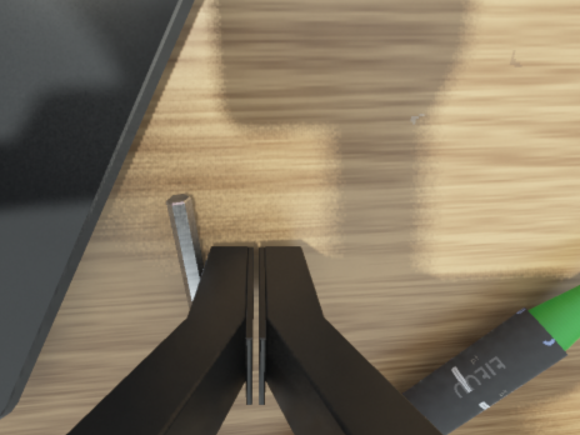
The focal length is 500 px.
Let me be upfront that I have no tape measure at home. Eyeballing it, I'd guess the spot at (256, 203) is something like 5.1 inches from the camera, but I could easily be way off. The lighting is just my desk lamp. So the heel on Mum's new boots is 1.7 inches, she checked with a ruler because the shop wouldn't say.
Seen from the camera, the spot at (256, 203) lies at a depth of 3.7 inches.
